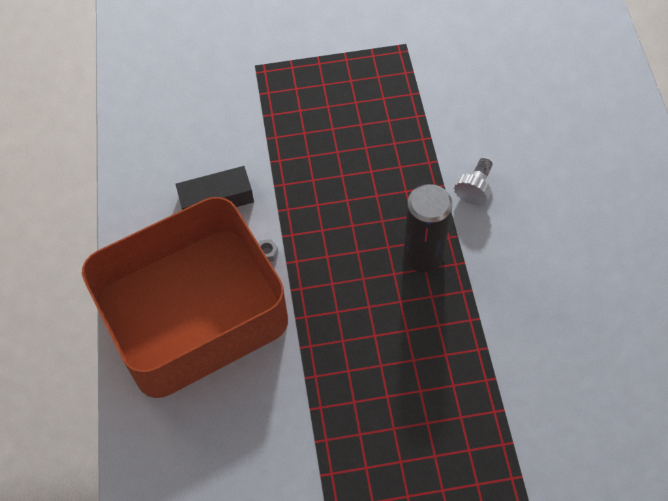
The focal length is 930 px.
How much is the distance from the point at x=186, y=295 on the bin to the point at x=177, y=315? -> 29mm
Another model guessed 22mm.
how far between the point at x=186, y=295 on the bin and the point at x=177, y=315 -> 29mm
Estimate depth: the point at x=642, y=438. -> 1083mm
